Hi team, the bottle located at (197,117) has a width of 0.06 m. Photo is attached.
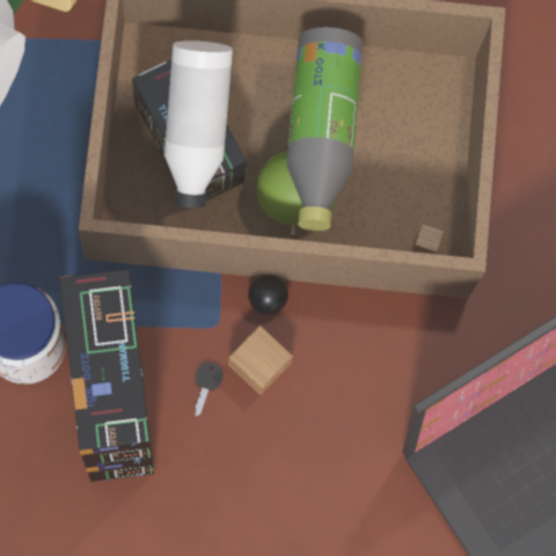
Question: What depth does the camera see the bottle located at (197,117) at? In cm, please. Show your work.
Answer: Actual span = 6.0 cm, as given
Opposite edges: (166, 122), (225, 127)
Span in the image = √((225 - 166)² + (127 - 122)²) = 59 px
Focal length ≈ 2080 px
Depth = focal length × actual span / span in the image = 2080 × 6.0 / 59 = 211.5 cm
